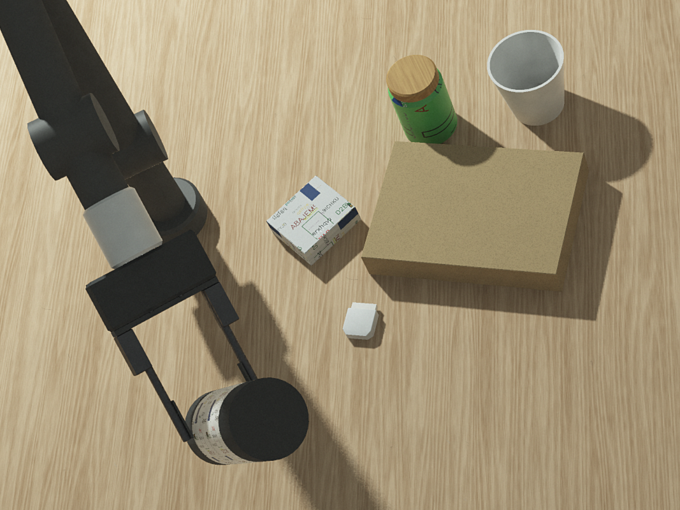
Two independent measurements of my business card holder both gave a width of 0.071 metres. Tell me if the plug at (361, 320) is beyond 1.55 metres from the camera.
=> yes
